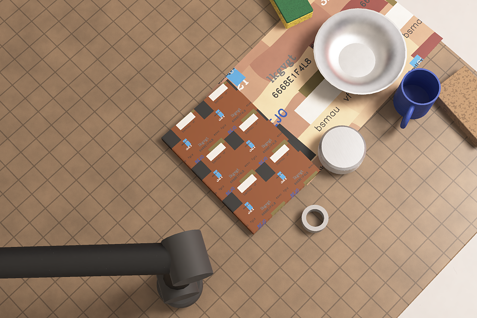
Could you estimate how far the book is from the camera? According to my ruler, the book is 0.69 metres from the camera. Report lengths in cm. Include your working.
Depth = 69.0 cm (given)
Answer: 69.0 cm
